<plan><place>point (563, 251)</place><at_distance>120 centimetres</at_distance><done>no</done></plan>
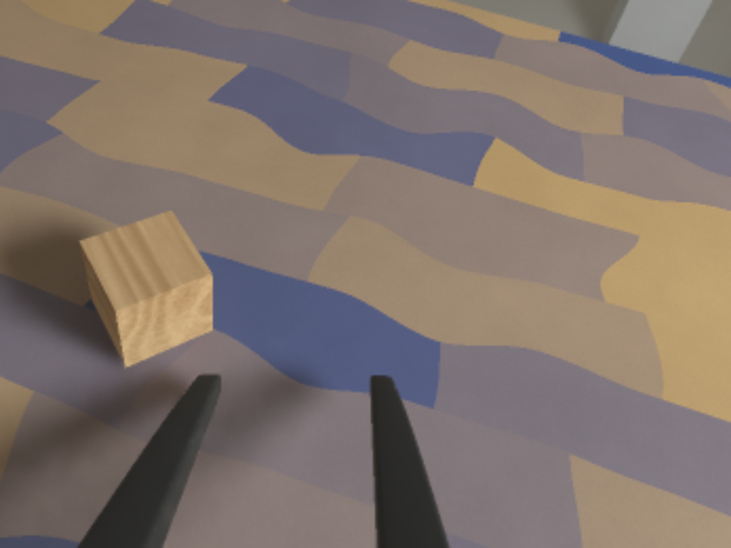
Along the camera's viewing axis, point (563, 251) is 21.1 centimetres out.
